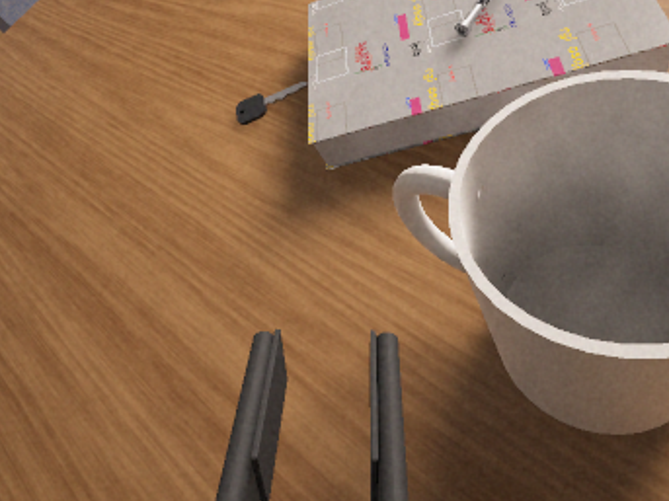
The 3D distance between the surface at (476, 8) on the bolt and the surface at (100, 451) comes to 12.6 inches.
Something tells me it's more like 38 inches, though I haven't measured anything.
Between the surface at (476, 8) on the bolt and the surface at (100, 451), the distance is 12.6 inches.
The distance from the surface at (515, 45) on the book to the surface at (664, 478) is 8.2 inches.
